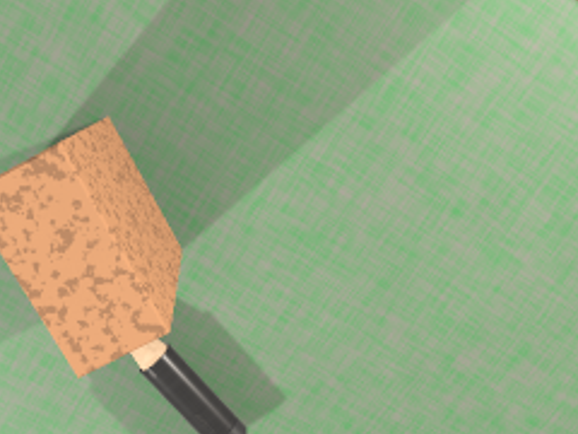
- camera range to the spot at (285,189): 31 centimeters
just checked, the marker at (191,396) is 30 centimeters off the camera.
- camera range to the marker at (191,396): 30 centimeters
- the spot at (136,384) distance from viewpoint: 31 centimeters
